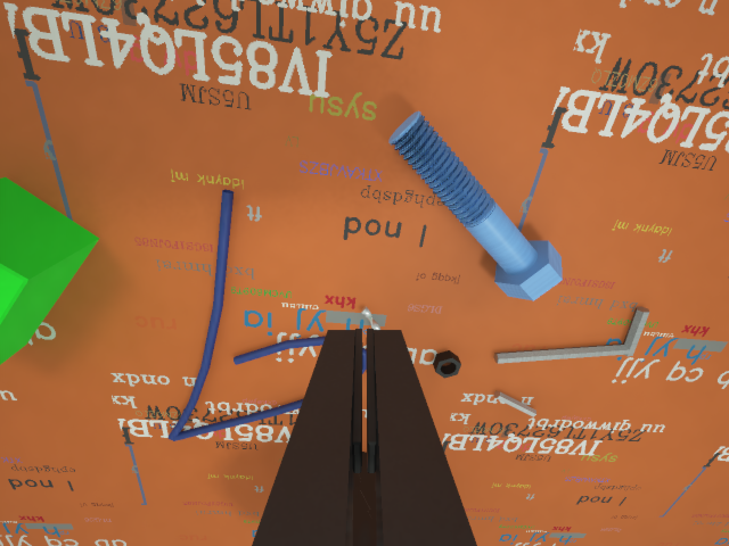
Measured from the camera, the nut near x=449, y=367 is 19.7 centimetres away.
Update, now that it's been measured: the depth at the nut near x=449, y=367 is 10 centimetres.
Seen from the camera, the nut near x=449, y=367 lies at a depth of 10 centimetres.
